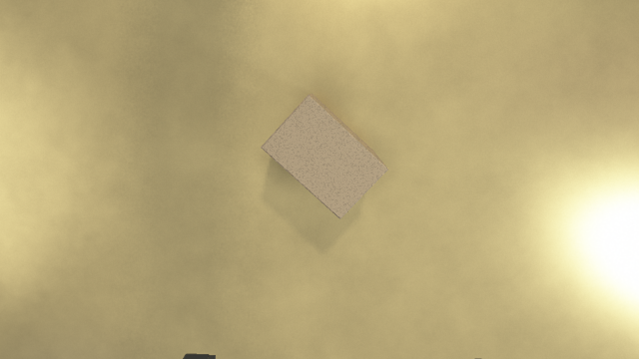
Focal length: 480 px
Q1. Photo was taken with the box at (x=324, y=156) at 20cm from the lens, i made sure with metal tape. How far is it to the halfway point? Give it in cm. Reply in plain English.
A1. Going by the figure you gave, it's 10cm.

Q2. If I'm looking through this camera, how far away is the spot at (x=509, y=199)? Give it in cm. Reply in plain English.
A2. It's 26.9cm away.

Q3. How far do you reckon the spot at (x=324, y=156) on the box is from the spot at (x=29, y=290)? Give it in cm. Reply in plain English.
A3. 20.6cm

